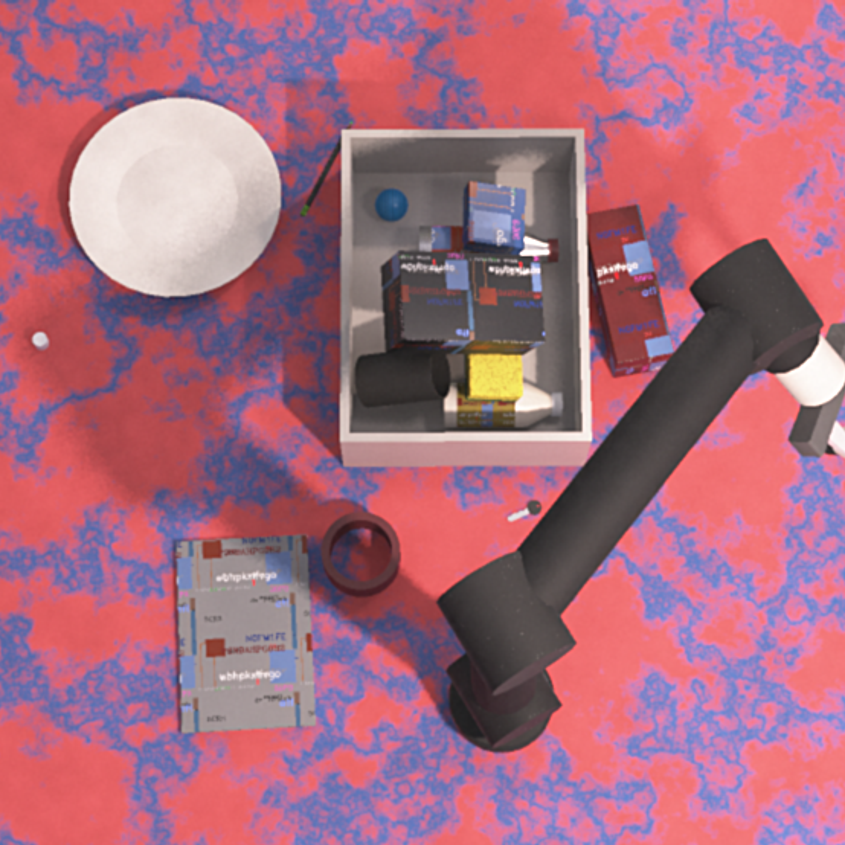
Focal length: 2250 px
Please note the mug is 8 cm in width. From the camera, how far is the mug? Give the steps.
Physical size: about 8.0 cm (your figure)
Endpoints: (399, 353), (405, 403)
Size in pixels = sqrt((405 - 399)^2 + (403 - 353)^2) = 50 px
Depth = focal length * physical size / size in pixels = 2250 * 8.0 / 50 = 360.0 cm
